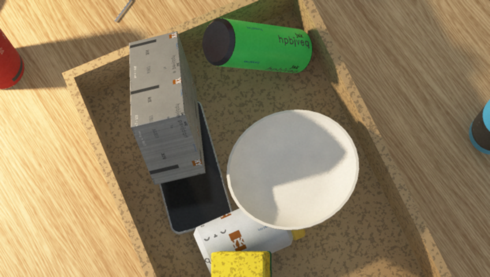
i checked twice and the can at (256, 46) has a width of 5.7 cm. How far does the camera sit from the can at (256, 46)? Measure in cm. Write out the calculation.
Real size = 5.7 cm (from the question)
Edges: (254, 68), (260, 24)
Apparent size = √((260 - 254)² + (68 - 24)²) = 44 px
Focal length ≈ 900 px
Distance from the camera = focal length × real size / apparent size = 900 × 5.7 / 44 = 116.6 cm
